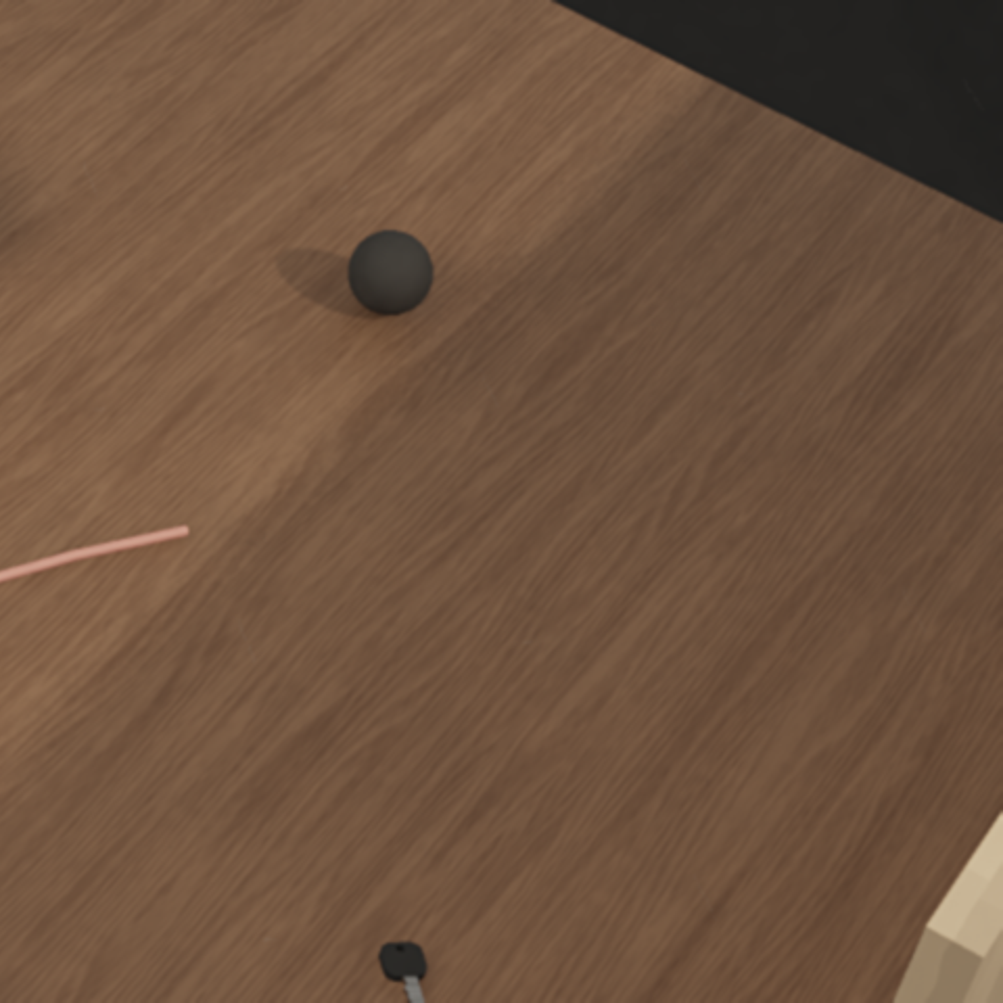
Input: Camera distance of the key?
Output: The depth is 1.67 meters.
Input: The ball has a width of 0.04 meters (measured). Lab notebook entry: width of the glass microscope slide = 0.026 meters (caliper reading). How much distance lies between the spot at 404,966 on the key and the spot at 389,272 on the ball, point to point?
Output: It comes to 0.41 meters.
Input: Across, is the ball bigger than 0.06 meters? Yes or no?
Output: No.
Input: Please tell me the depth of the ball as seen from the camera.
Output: The depth is 1.91 meters.
